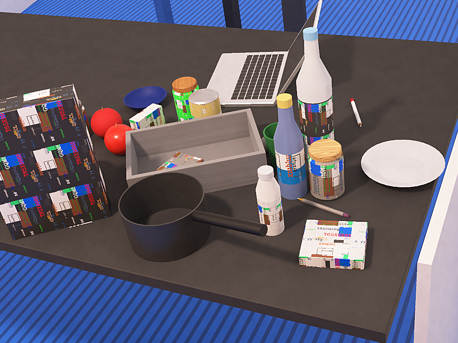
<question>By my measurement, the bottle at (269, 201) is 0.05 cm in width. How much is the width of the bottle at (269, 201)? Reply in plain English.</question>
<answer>0.05 cm can't be right. It looks like about 0.05 metres.</answer>
